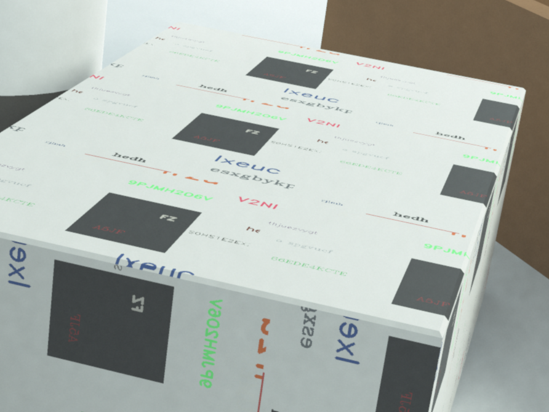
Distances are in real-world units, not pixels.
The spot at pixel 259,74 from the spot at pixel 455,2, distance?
123 millimetres

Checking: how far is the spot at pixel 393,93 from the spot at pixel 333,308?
138 millimetres

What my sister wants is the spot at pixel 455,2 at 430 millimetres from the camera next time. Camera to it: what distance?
458 millimetres

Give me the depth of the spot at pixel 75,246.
241 millimetres

